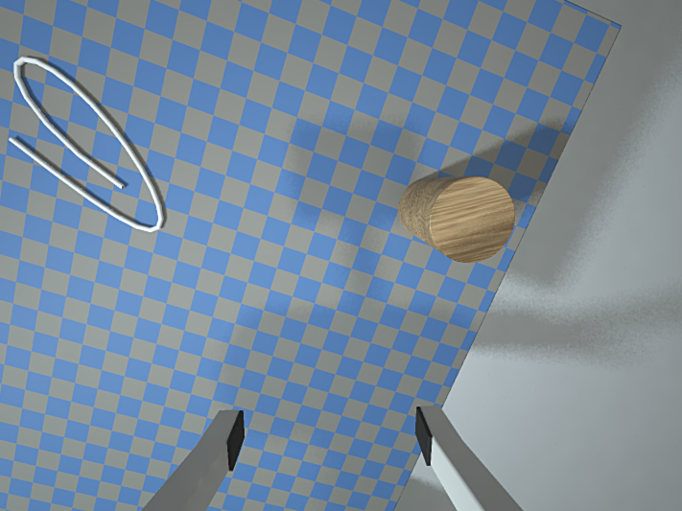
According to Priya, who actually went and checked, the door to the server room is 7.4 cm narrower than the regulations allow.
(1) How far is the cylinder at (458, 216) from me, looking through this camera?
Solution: It's roughly 18.3 cm from the lens.
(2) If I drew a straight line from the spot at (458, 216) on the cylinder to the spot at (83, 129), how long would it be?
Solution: About 27.7 cm apart.
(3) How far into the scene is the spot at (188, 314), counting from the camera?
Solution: Its depth is about 28.3 cm.
